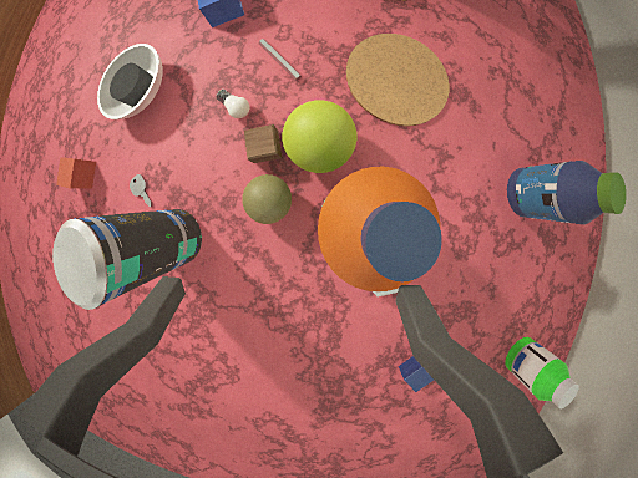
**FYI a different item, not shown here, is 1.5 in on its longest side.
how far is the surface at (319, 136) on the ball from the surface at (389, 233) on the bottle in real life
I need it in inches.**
The distance is about 4 in.

